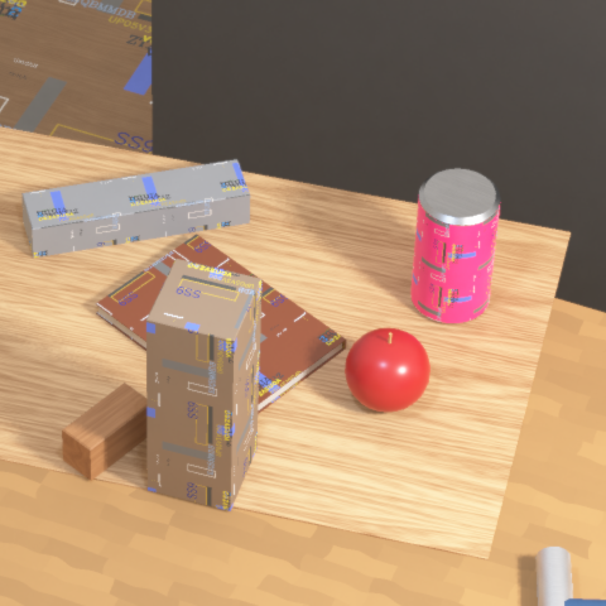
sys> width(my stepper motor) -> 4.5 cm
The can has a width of 6 cm.
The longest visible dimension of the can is 13 cm.
